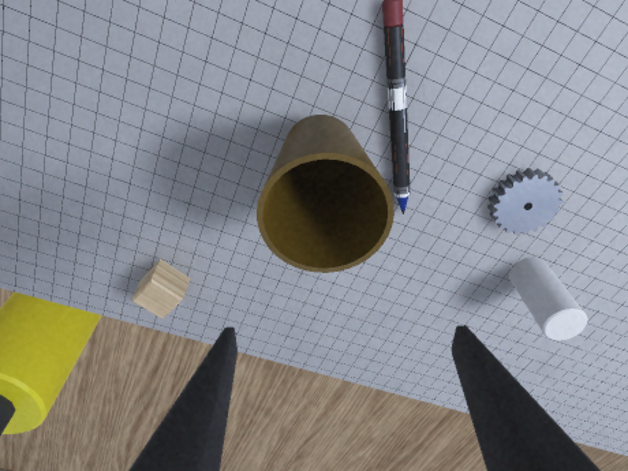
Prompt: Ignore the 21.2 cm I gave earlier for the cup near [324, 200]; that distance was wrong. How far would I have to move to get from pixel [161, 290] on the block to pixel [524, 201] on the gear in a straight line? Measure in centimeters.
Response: 25.5 centimetres.

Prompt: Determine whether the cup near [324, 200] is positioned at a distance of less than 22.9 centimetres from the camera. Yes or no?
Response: No.

